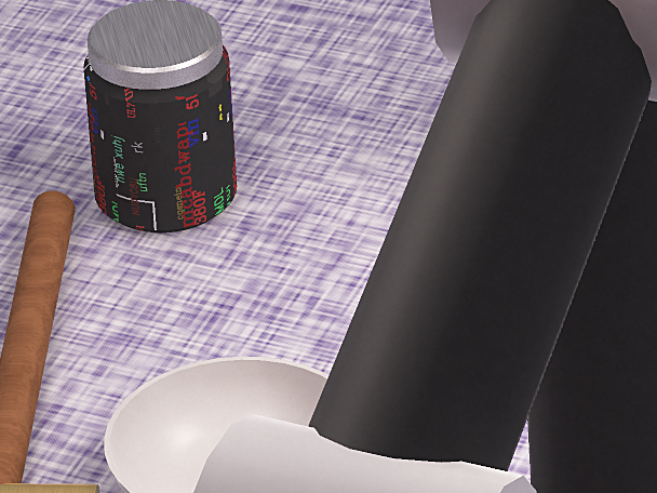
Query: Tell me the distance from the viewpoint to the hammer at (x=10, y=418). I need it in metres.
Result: 2.042 m
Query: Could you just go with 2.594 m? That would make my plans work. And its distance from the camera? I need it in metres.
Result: 2.042 m
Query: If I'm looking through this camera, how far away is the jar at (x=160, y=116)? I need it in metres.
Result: 2.17 m
